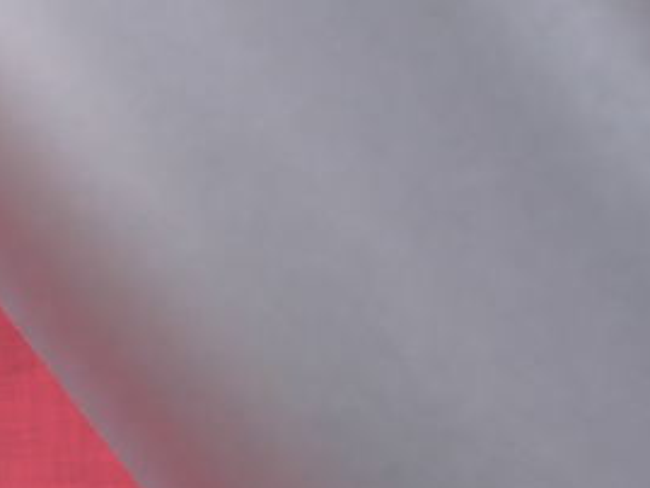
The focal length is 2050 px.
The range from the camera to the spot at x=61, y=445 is 68.6 centimeters.
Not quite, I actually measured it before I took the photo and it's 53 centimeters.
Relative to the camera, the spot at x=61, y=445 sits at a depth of 53 centimeters.
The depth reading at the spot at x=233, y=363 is 15.4 centimeters.
